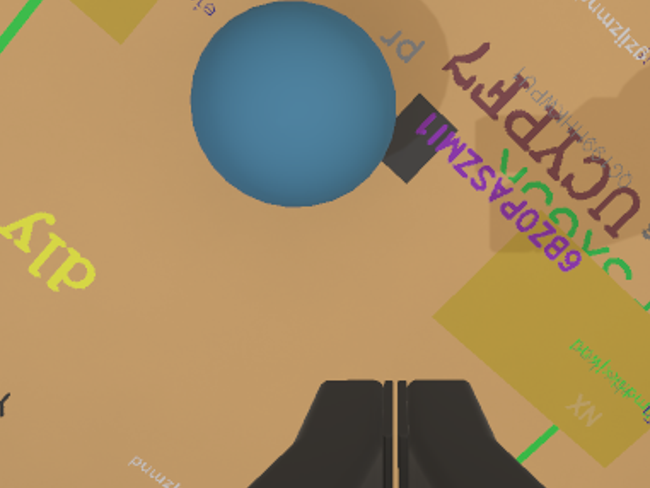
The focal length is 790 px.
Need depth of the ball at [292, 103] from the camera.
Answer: 13.9 centimetres
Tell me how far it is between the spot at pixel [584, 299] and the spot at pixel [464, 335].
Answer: 3 centimetres
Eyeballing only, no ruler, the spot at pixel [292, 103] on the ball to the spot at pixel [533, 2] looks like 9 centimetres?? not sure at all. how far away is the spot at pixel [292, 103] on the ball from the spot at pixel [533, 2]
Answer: 6.4 centimetres
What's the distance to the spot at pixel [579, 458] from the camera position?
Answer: 19.9 centimetres
